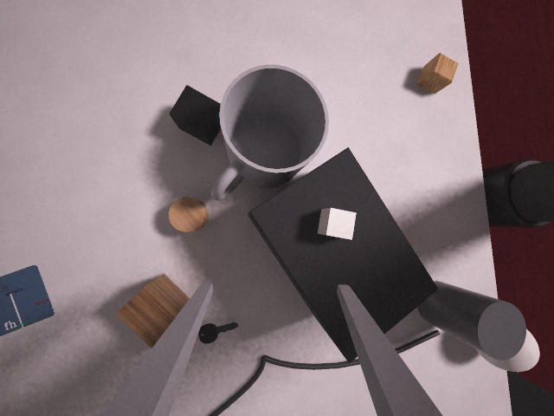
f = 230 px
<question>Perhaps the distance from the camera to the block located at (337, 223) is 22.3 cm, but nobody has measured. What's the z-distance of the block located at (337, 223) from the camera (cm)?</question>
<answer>16.1</answer>
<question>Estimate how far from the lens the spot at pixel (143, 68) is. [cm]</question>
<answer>25.4</answer>
